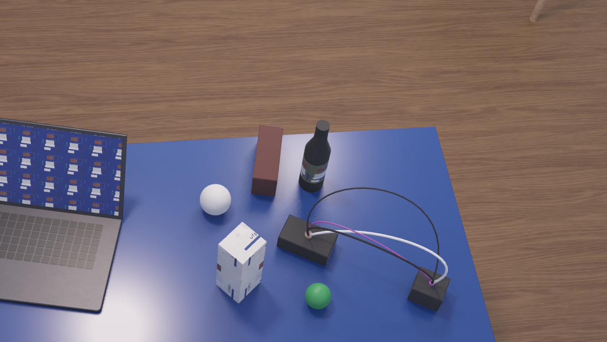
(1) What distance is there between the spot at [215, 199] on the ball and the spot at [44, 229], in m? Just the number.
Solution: 0.38
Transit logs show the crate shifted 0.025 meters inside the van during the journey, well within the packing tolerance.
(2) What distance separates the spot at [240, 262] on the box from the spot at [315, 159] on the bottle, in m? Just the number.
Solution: 0.34
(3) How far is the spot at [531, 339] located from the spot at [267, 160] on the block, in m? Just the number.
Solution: 1.18
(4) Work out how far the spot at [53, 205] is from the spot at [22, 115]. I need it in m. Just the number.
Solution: 1.11
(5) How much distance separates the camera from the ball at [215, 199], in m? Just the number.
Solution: 1.92
